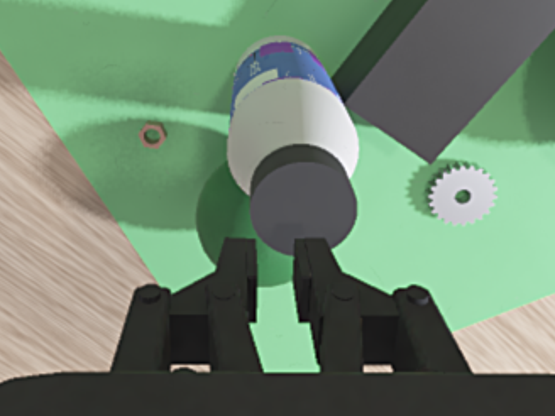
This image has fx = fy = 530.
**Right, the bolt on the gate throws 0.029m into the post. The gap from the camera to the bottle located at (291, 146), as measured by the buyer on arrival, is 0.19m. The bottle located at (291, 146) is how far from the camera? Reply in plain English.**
It's 0.19m.

